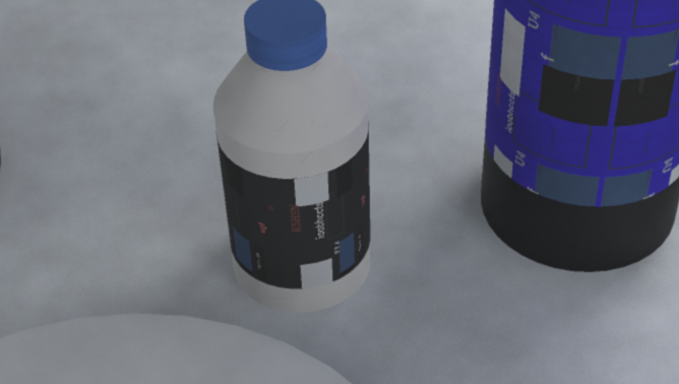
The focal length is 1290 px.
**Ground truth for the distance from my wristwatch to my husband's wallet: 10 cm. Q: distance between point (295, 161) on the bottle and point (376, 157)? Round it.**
A string stretched from point (295, 161) on the bottle to point (376, 157) would measure 13 cm.

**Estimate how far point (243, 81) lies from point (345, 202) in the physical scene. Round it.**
Straight-line distance, point (345, 202) to point (243, 81): 6 cm.

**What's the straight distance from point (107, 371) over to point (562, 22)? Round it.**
The Euclidean distance from point (107, 371) to point (562, 22) measures 22 cm.

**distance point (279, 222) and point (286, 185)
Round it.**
The vector from point (279, 222) to point (286, 185) has a length of 2 cm.

